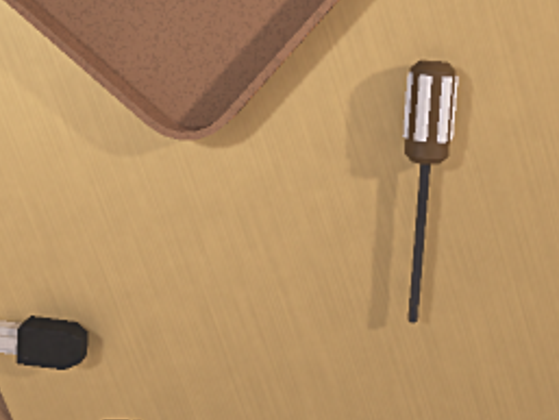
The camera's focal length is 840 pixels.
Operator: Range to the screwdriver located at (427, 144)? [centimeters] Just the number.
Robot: 32.8
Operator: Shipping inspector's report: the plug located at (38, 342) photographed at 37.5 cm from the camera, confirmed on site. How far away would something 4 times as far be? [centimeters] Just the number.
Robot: 150
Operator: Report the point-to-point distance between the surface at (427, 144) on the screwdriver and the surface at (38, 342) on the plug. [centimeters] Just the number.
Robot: 18.6
